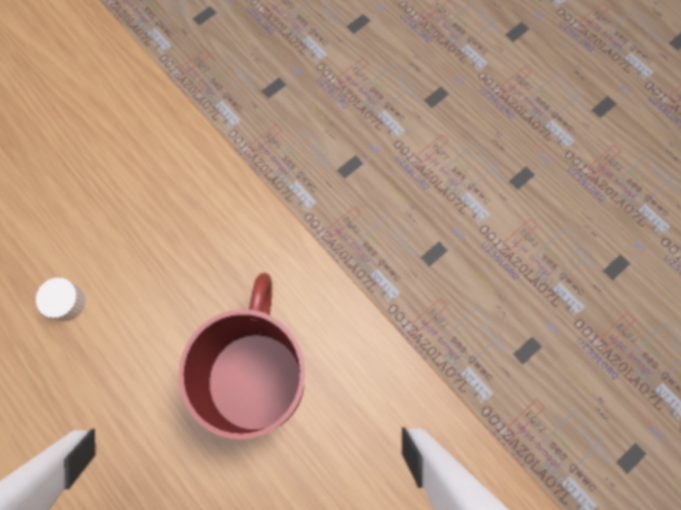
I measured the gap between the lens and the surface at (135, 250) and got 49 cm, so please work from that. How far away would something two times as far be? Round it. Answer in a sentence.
That would be 98 cm.

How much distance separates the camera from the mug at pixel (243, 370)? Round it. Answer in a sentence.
The depth of the mug at pixel (243, 370) is 47 cm.

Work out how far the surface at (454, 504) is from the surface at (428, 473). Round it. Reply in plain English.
Straight-line distance, the surface at (454, 504) to the surface at (428, 473): 2 cm.

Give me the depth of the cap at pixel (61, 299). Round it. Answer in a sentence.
The camera depth at the cap at pixel (61, 299) is 45 cm.

